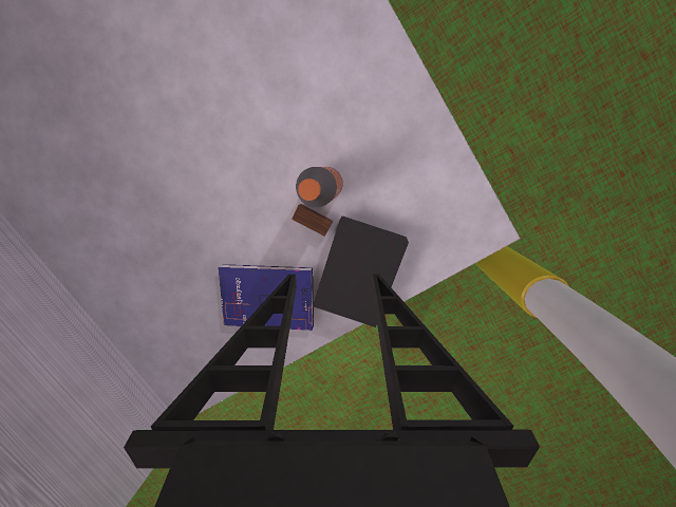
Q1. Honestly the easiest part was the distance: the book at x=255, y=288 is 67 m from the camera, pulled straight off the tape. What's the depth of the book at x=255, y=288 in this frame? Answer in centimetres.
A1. About 67.1 cm, going by the photo. Is 67 m a typo?

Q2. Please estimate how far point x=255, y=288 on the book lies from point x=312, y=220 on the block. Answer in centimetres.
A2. 19.4 cm.

